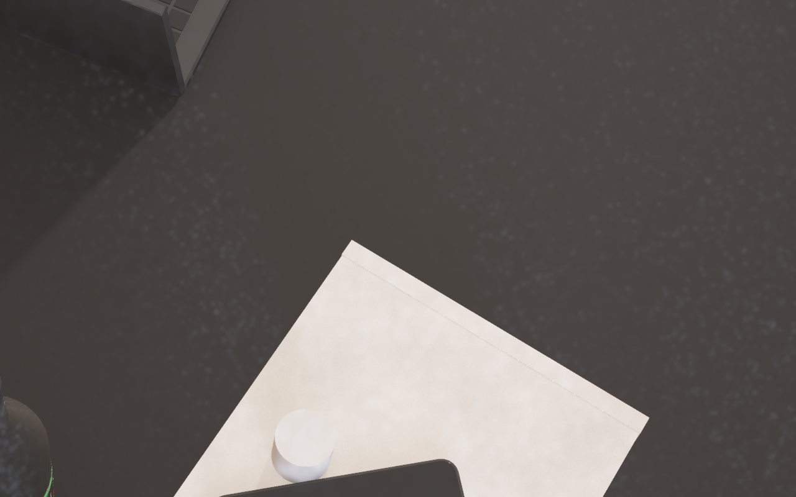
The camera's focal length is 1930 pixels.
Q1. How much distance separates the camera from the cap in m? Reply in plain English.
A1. That's 1.115 meters.

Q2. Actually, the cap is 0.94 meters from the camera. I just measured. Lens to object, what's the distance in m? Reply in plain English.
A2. That's 0.94 meters.

